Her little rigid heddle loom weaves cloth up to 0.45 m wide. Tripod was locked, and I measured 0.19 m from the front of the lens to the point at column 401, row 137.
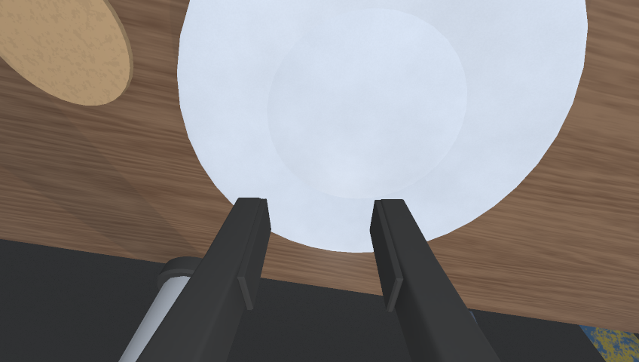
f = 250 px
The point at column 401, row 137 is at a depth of 0.19 m.
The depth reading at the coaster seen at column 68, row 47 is 0.16 m.
